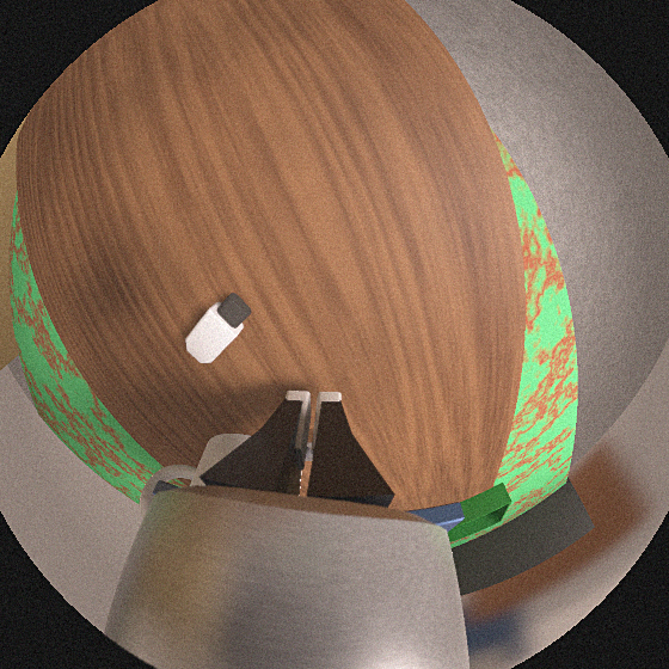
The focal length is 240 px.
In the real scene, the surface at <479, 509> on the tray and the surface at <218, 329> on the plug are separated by 0.306 metres, point to point.
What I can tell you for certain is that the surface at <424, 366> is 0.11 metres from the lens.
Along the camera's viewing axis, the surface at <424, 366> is 0.11 metres out.
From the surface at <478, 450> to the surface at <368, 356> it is 0.141 metres.
